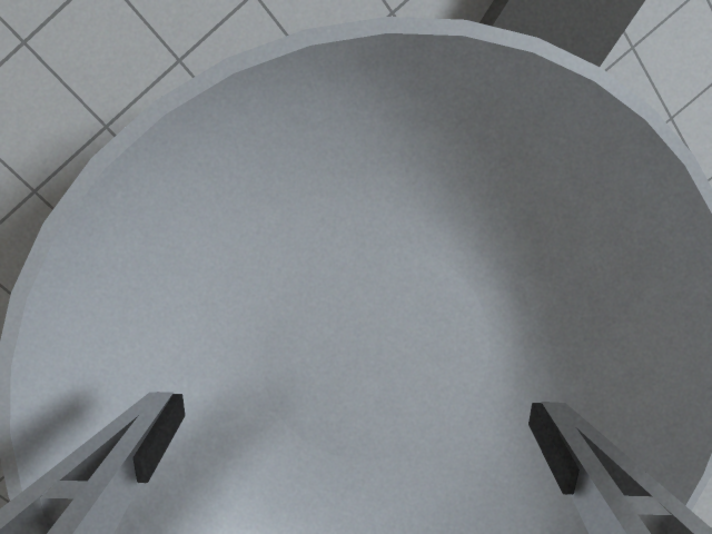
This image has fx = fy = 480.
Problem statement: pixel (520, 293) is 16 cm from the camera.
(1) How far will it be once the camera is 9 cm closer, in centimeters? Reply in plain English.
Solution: Going by the figure you gave, it's 7 cm.
